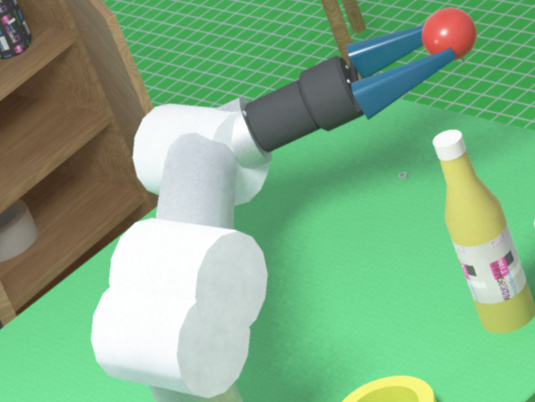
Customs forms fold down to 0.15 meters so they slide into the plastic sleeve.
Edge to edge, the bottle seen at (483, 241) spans 0.06 meters.
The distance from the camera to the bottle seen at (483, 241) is 2.47 meters.
